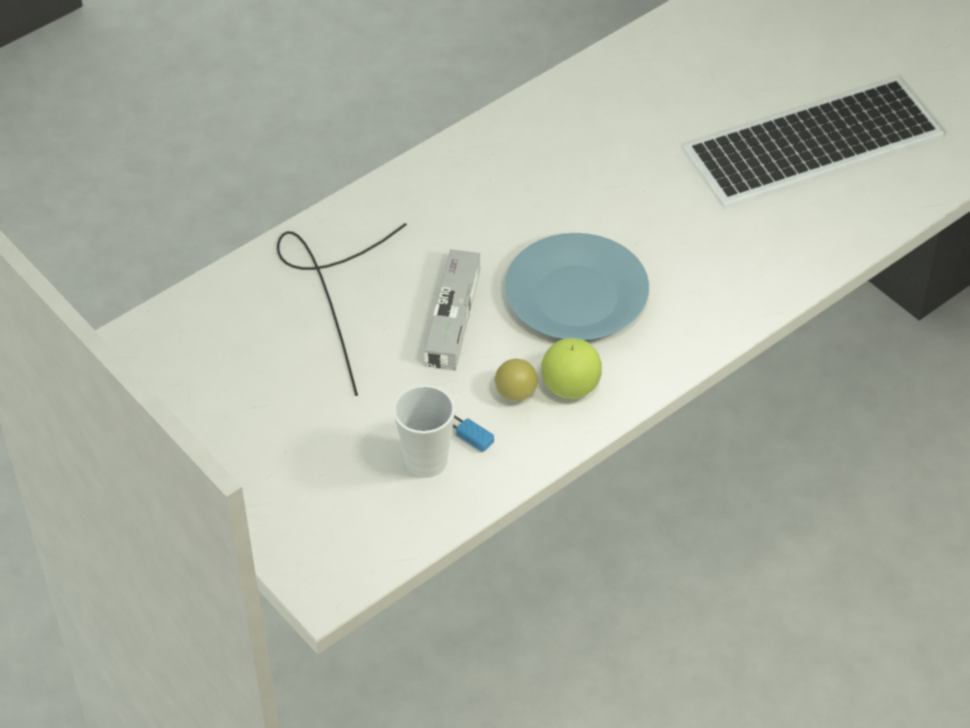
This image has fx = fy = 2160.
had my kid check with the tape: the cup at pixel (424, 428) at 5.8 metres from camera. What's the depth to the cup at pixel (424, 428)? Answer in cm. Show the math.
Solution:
Depth = 580.0 cm (your figure)
No estimate is needed, so the answer is 580.0 cm.
